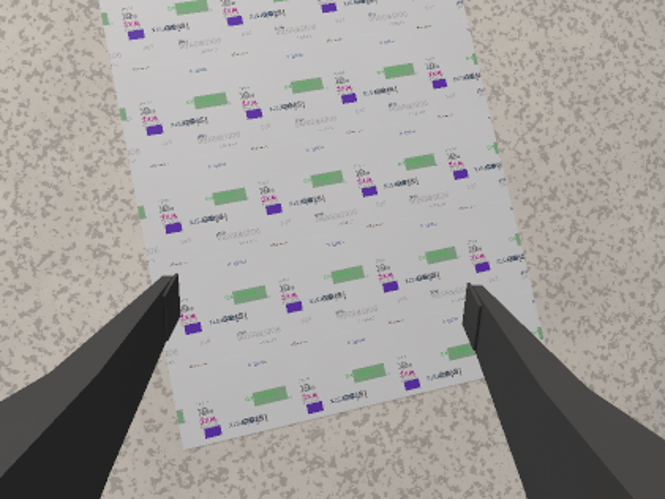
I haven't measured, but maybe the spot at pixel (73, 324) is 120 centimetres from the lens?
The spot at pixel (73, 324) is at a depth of 32.9 centimetres.
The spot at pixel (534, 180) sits 37.5 centimetres from the camera.
